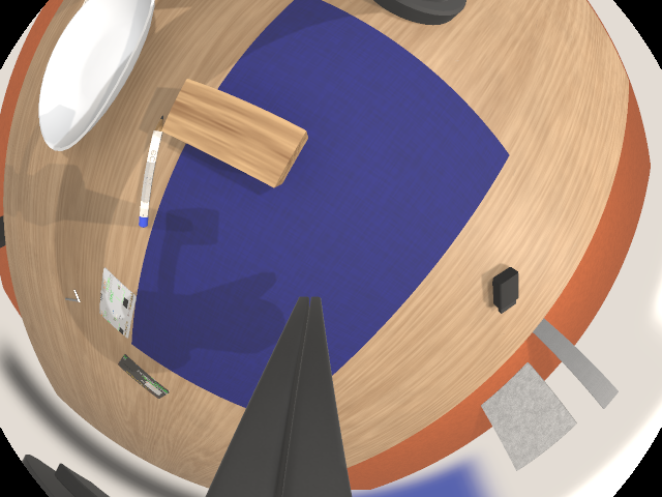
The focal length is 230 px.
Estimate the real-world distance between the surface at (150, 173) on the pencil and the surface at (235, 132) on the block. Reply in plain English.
Somewhere around 9.2 cm.
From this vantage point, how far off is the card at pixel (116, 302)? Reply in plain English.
About 18.3 cm.
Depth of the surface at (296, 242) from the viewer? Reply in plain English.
It's about 17.4 cm away.
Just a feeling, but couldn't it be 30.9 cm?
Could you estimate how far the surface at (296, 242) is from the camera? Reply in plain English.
17.4 cm.
